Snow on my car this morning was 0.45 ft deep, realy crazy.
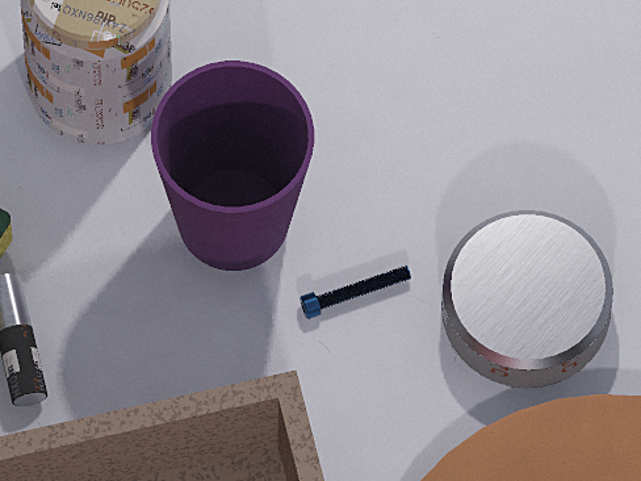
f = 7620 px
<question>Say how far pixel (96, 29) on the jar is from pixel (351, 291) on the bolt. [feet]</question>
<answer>Approximately 0.7 ft</answer>
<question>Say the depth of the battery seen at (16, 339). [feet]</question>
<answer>Approximately 12.5 ft</answer>
